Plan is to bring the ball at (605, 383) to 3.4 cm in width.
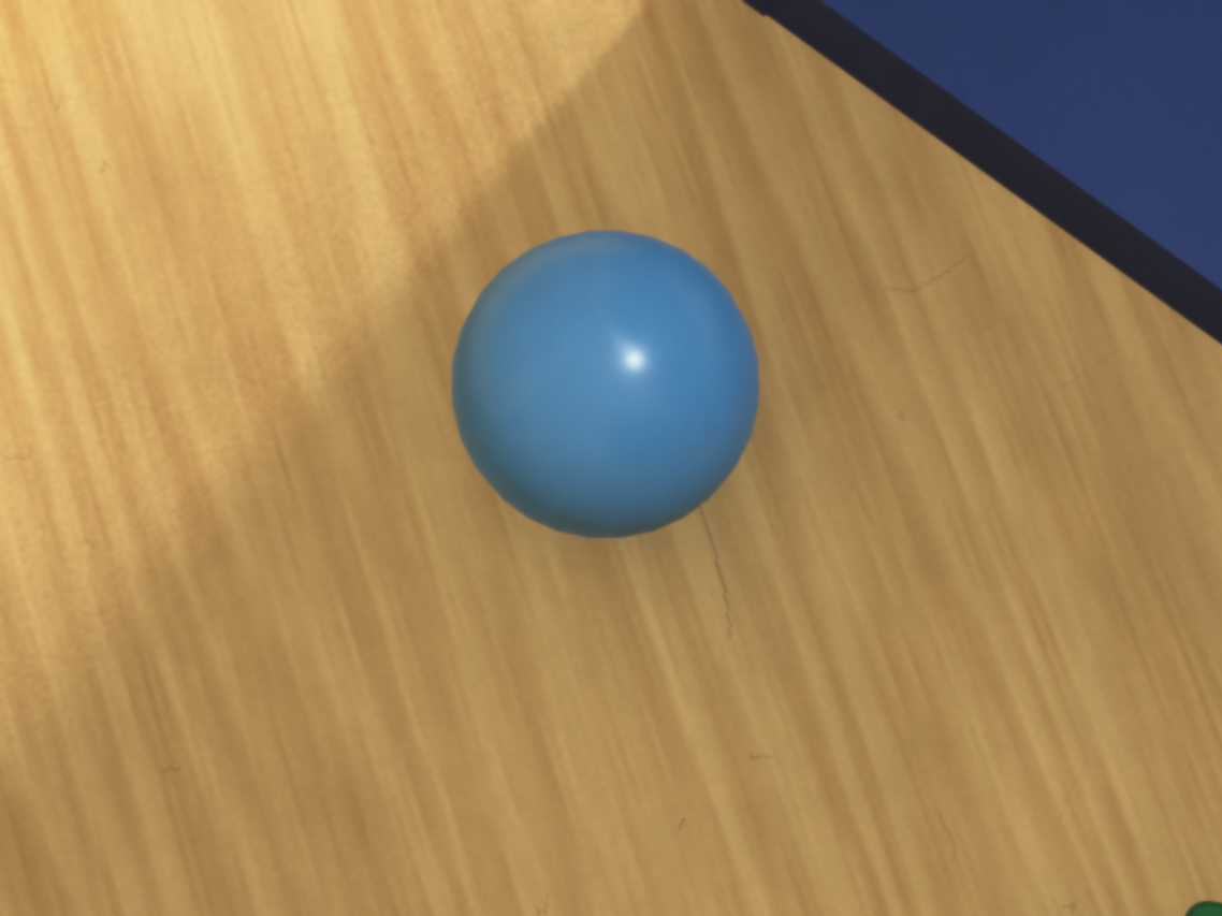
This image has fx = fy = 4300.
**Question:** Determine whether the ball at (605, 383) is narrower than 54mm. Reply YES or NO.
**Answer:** YES.

